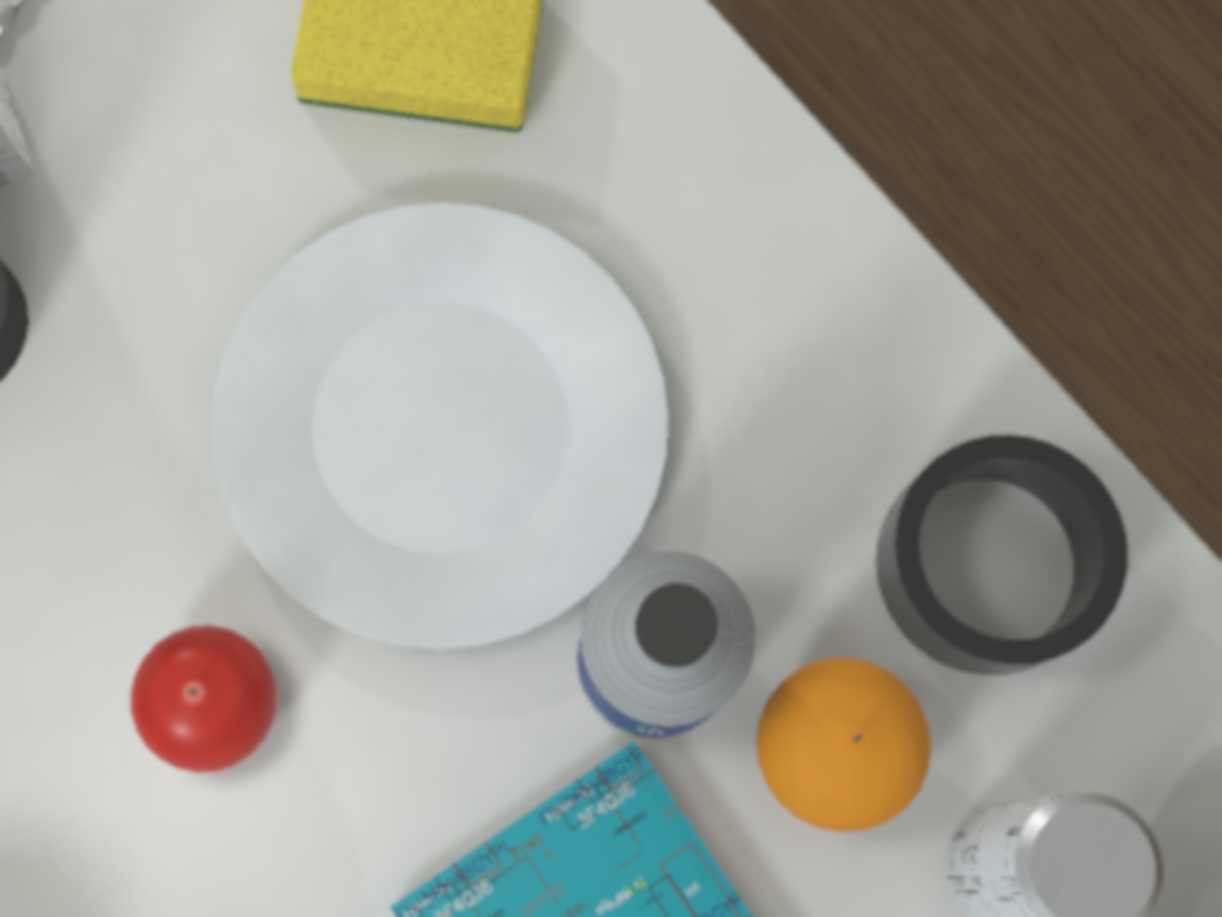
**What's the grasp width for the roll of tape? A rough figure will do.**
I'd put it at 4 in.

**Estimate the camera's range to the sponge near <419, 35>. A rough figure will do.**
Roughly 36 in.

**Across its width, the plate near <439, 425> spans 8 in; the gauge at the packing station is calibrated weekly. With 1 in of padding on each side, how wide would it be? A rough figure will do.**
That comes to 10 in.

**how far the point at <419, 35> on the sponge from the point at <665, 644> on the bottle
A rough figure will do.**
I get 13 in.

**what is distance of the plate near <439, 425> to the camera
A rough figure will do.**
The camera is 36 in from the plate near <439, 425>.

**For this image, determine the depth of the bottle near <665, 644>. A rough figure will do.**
That's 30 in.

